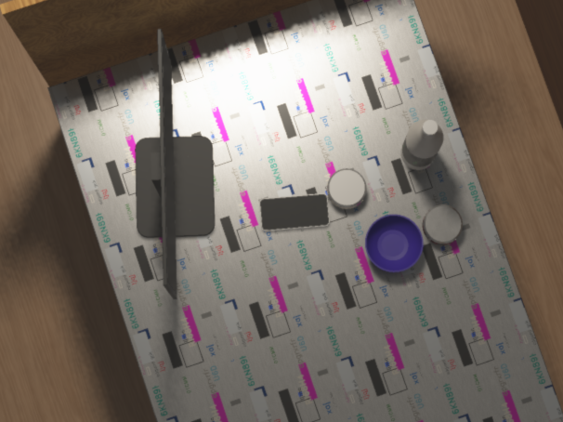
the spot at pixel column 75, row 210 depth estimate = 4.31 m
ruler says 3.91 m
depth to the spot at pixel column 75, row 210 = 3.91 m
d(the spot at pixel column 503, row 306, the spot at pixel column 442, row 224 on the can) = 0.2 m
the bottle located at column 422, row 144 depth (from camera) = 3.13 m
